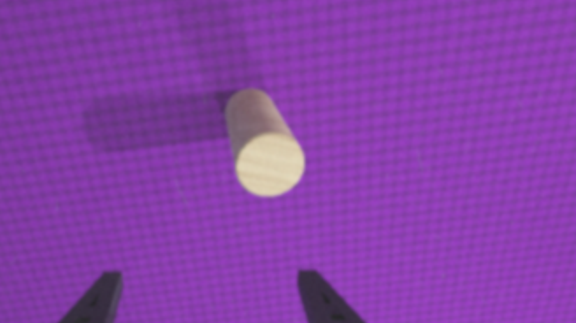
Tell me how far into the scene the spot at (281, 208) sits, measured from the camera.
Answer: About 28.4 centimeters.
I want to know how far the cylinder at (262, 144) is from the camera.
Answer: It's roughly 17.5 centimeters from the lens.
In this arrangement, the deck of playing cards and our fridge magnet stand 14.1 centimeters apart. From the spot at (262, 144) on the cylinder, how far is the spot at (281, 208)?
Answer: About 11.6 centimeters, straight-line.
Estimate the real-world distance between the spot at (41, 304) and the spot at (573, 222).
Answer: 38.3 centimeters
